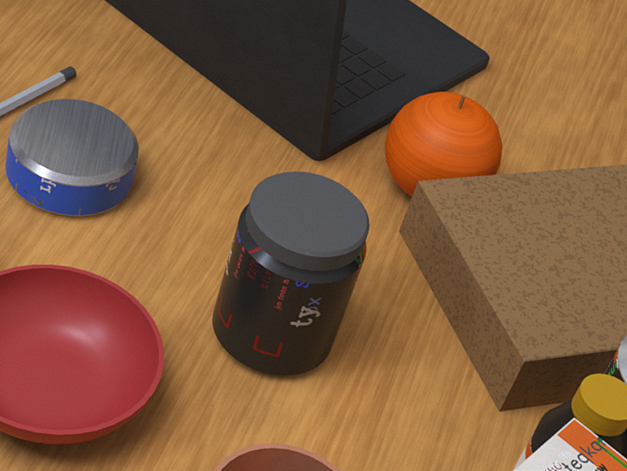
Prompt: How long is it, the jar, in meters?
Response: 0.121m or so.

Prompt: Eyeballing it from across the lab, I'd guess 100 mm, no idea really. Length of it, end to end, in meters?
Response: 0.121m.

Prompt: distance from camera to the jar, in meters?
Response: Approximately 0.802m.

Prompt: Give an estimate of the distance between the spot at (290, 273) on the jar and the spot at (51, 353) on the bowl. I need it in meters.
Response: About 0.15m, straight-line.

